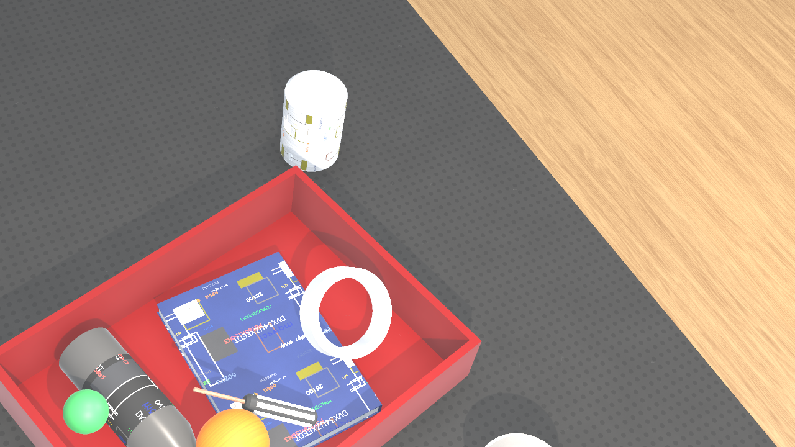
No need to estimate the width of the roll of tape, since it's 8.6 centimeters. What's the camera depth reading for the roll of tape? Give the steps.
Actual span = 8.6 cm, as given
Opposite edges: (300, 312), (391, 312)
Apparent span = 391 - 300 = 91 px
Focal length ≈ 1090 px
Depth = focal length × actual span / apparent span = 1090 × 8.6 / 91 = 103.0 cm
